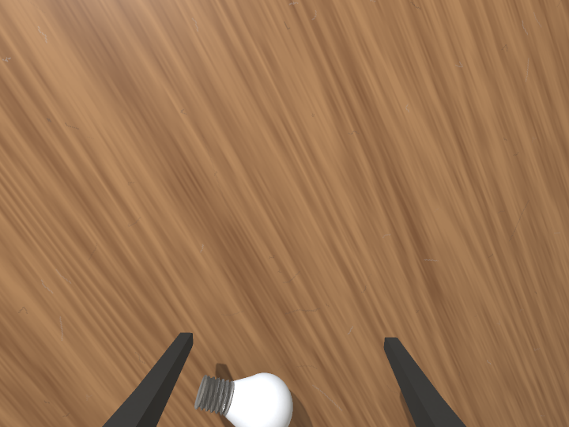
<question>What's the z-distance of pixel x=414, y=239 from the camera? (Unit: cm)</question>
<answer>Estimated at 15.2 centimeters.</answer>
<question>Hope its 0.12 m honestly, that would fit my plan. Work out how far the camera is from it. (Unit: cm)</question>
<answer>Its depth is about 15.2 centimeters.</answer>
